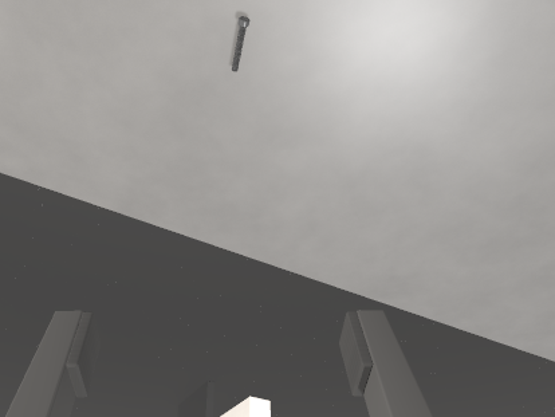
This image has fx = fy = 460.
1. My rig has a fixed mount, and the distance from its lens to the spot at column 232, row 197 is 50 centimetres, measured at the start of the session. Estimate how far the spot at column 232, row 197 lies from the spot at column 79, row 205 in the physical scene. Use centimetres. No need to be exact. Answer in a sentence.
I get 158 centimetres.
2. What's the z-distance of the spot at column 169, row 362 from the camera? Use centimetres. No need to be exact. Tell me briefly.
296 centimetres.
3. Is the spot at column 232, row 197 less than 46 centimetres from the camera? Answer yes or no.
No
